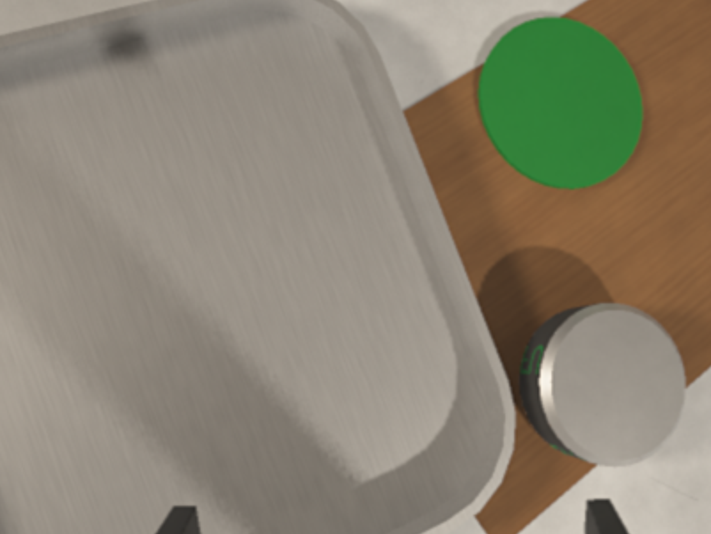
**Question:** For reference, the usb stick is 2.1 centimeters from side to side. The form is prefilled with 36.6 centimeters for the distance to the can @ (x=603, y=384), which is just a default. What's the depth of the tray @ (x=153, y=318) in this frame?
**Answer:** The depth at the tray @ (x=153, y=318) is 32.1 centimeters.

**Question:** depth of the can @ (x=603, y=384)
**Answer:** The can @ (x=603, y=384) sits 31.9 centimeters from the camera.

